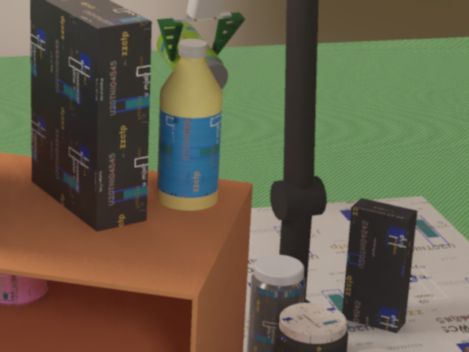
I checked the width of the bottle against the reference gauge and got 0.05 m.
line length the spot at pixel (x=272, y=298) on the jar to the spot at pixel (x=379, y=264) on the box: 0.15 m.
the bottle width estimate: 0.05 m.
